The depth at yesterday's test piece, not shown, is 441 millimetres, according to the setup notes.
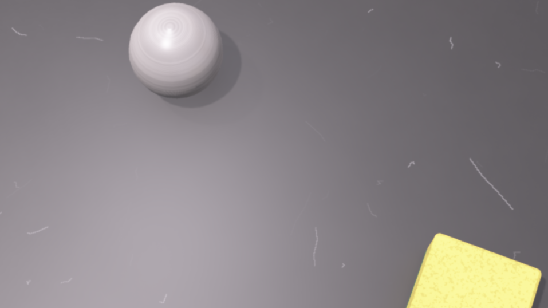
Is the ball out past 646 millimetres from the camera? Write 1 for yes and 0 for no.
0
